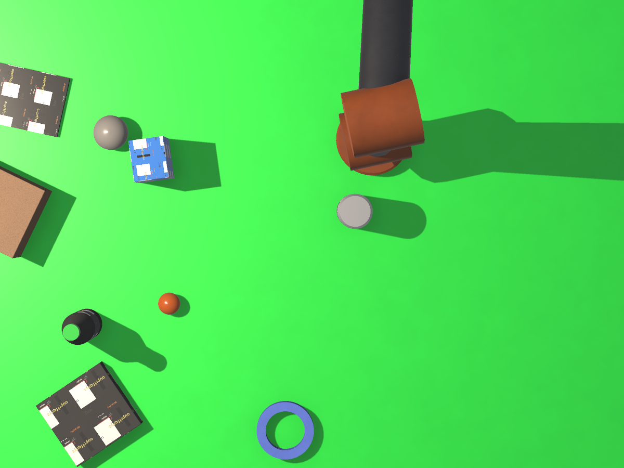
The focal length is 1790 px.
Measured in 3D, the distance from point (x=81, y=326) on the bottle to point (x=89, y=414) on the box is 0.23 m.
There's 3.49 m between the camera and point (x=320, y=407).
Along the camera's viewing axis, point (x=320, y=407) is 3.49 m out.
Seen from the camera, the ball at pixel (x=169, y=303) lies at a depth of 3.44 m.
